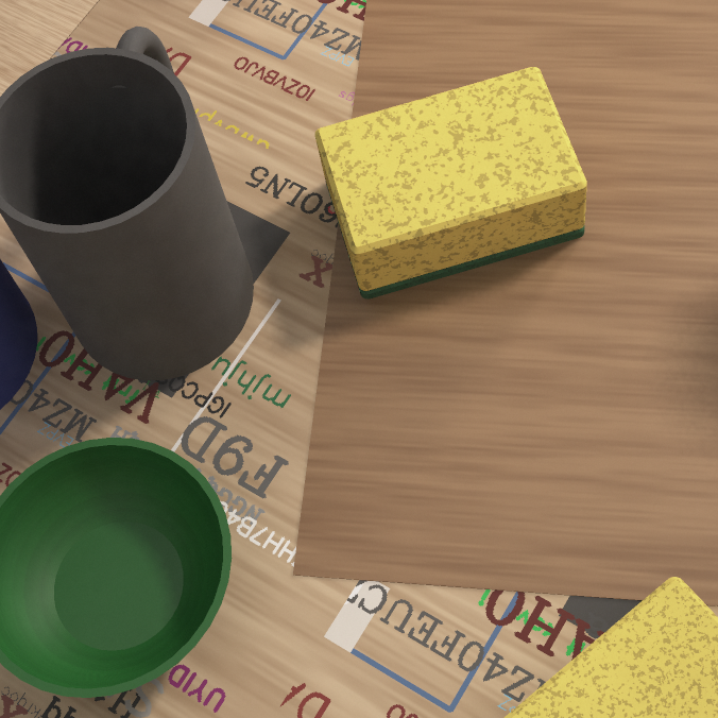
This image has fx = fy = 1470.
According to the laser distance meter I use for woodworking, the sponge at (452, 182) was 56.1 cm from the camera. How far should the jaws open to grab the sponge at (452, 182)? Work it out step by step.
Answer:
Depth = 56.1 cm (from the question)
Edge pixels: (336, 215), (572, 147)
Span in pixels = √((572 - 336)² + (215 - 147)²) = 246 px
Actual span = depth · span in pixels / focal length = 56.1 · 246 / 1470 = 9.4 cm
